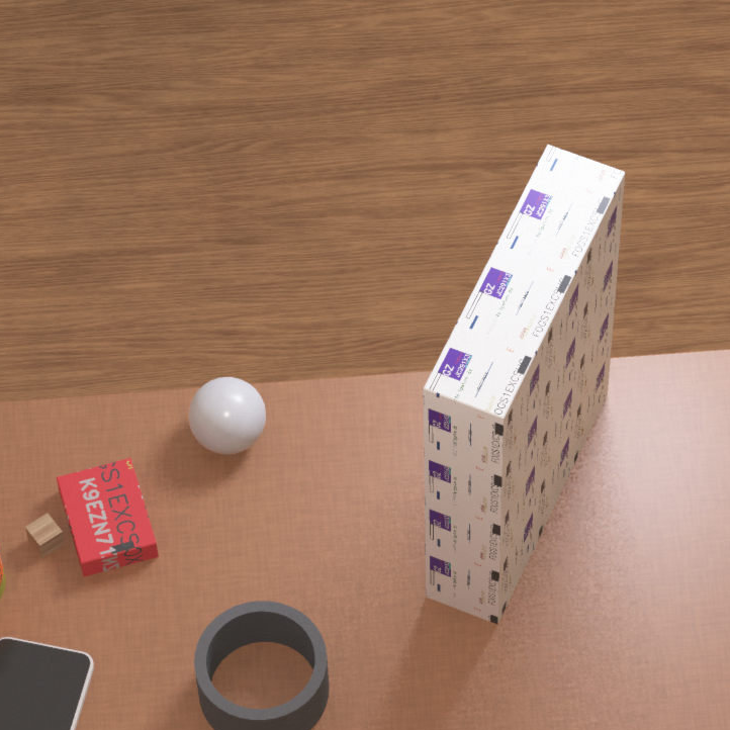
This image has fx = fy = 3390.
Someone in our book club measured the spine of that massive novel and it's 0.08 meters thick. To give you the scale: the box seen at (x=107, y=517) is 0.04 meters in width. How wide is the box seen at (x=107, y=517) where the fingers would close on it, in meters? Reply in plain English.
0.04 meters
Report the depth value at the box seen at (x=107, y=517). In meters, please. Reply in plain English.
It's 1.76 meters away.
